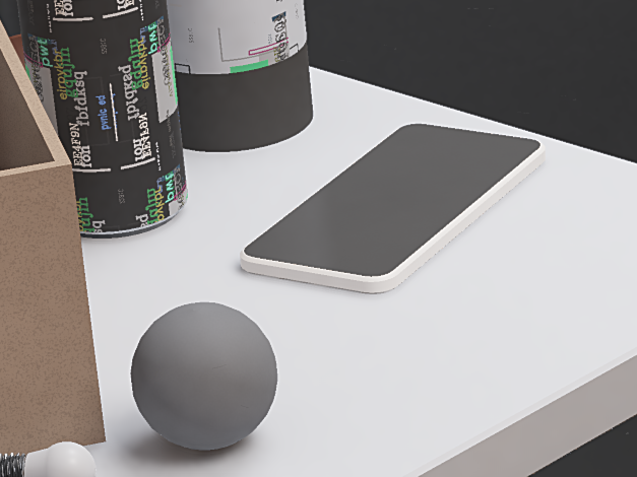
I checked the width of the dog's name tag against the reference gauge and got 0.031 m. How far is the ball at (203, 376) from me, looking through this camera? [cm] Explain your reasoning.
Actual span: about 5.7 cm
Opposite edges: (130, 376), (277, 376)
Span in the image = 277 - 130 = 147 px
Focal length: about 3350 px
Depth = focal length * actual span / span in the image = 3350 * 5.7 / 147 = 129.9 cm
